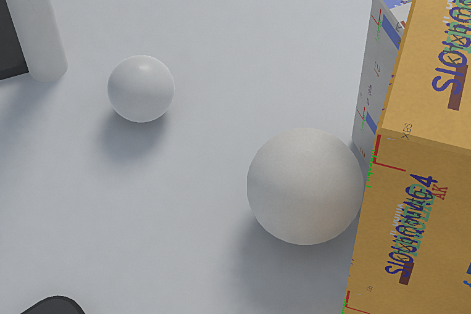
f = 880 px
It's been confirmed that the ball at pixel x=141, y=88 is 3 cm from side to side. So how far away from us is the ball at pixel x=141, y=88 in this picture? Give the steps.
True size = 3.0 cm, as given
Edge pixels: (107, 88), (174, 88)
Apparent size = 174 − 107 = 67 px
Depth = focal length × true size ÷ apparent size = 880 × 3.0 ÷ 67 = 39.4 cm
